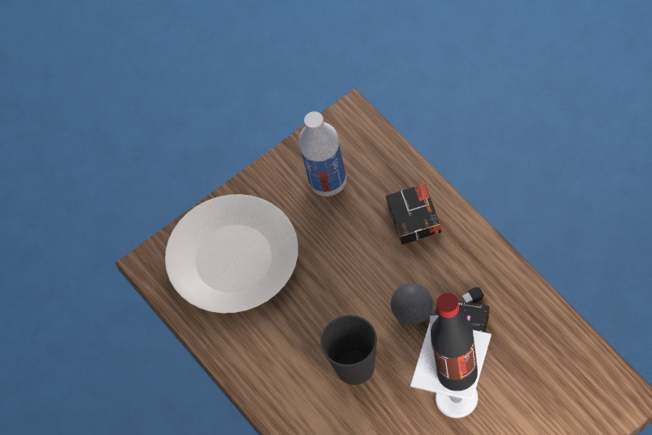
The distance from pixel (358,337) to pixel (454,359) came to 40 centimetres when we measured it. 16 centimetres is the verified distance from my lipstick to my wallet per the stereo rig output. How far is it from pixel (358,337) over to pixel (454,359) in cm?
40
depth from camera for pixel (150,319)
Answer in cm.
530
